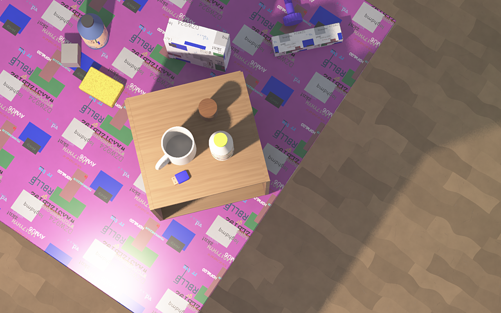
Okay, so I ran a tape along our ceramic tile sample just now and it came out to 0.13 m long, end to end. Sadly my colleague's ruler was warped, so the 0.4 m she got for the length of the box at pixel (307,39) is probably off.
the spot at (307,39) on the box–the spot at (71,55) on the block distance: 0.6 m
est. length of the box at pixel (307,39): 0.2 m
